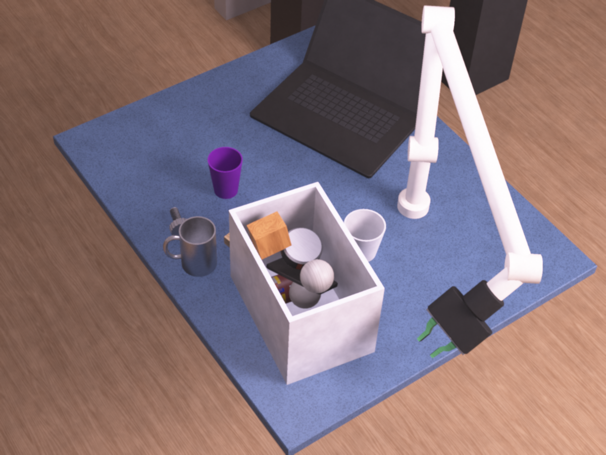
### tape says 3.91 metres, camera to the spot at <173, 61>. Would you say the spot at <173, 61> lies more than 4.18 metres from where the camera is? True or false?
false

